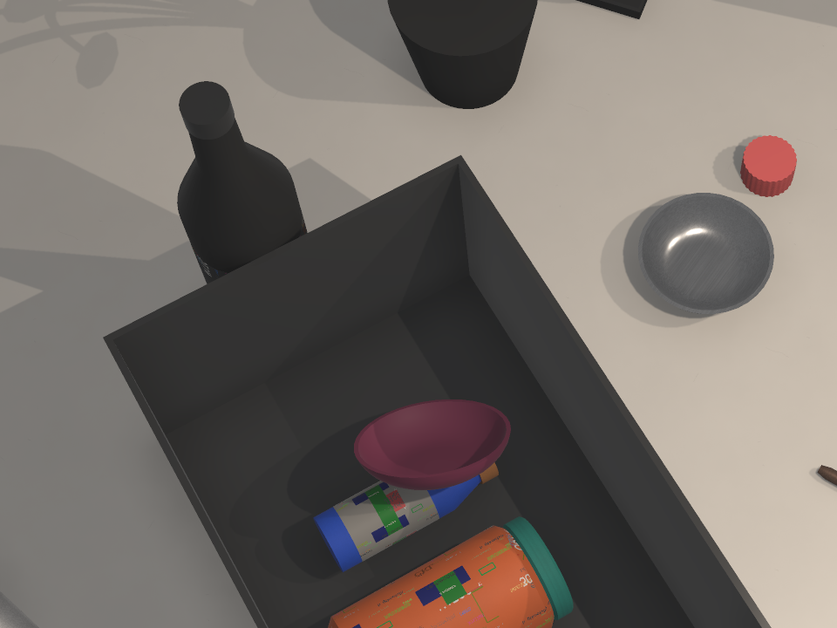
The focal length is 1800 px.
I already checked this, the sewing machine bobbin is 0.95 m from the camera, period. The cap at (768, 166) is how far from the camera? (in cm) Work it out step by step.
Real size ≈ 4.0 cm
Edge pixels: (742, 159), (793, 172)
Size in pixels = sqrt((793 - 742)^2 + (172 - 159)^2) = 53 px
Depth = focal length * real size / size in pixels = 1800 * 4.0 / 53 = 135.8 cm
